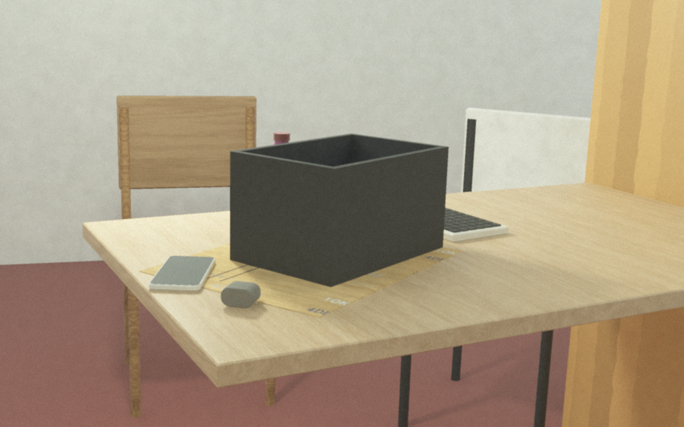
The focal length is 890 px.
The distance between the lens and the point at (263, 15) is 3913 millimeters.
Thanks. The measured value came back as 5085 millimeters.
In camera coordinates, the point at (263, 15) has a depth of 5085 millimeters.
